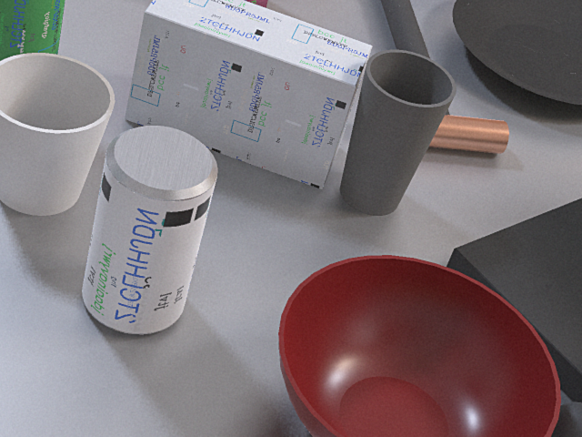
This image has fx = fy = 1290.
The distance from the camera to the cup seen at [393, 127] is 894 millimetres.
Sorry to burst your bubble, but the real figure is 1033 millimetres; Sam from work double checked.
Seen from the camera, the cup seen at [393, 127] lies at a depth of 1033 millimetres.
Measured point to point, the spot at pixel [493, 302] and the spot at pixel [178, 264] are 237 millimetres apart.
